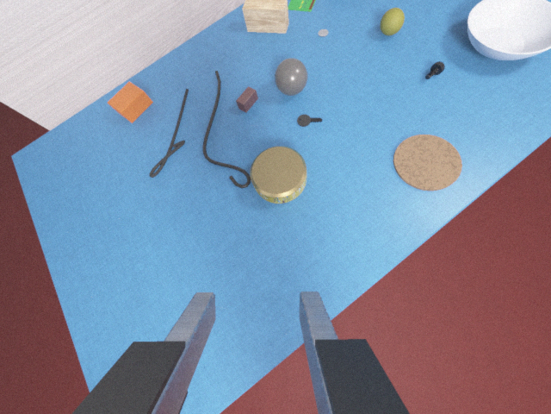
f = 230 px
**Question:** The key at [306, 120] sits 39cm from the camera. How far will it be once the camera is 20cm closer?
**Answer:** It works out to 19cm.

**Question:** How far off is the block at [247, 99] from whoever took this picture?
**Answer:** The distance between the lens and the block at [247, 99] is 39.8cm.

